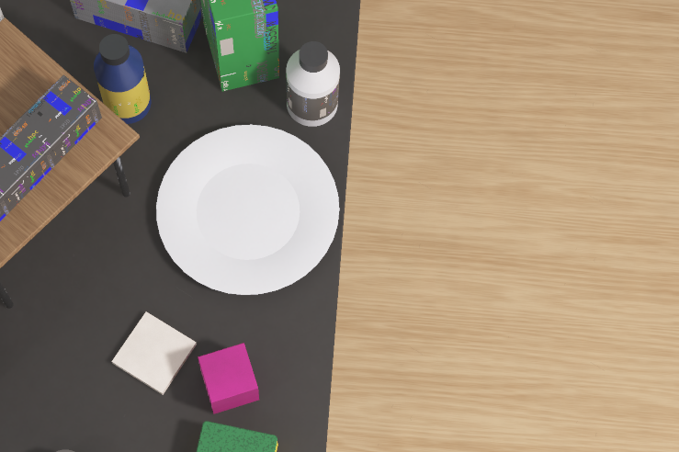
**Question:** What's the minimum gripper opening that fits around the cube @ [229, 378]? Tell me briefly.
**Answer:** Roughly 0.05m.

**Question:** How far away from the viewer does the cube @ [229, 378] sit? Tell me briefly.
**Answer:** 1.32m.

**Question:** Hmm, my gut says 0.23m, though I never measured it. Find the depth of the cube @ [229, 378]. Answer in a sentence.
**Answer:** I'd estimate 1.32m.

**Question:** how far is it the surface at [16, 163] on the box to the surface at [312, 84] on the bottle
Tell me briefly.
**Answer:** Around 0.32m, point to point.

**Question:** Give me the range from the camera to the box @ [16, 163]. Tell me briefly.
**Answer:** 1.27m, roughly.

